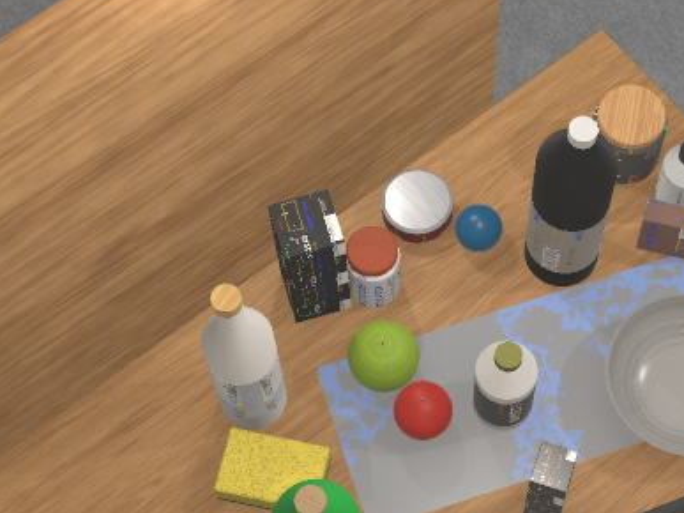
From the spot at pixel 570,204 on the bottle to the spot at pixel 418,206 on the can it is 0.26 m.
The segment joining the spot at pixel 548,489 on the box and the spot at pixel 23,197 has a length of 0.7 m.
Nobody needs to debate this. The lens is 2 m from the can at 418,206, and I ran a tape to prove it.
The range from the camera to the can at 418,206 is 2 m.
